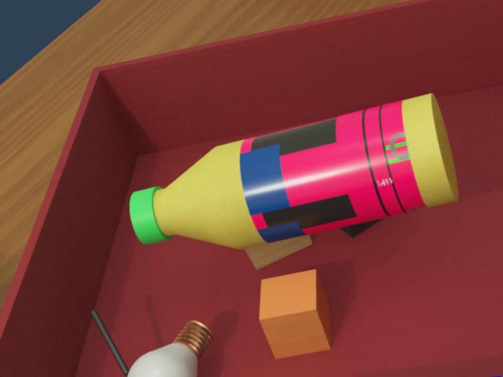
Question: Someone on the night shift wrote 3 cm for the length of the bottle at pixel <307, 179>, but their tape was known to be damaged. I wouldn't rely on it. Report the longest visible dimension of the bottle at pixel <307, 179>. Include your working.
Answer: Distance from the camera ≈ 55.5 cm
Edge pixels: (131, 218), (449, 146)
Apparent size = √((449 − 131)² + (218 − 146)²) = 326 px
Focal length ≈ 1050 px
Physical size = distance from the camera × apparent size ÷ focal length = 55.5 × 326 ÷ 1050 = 17.2 cm
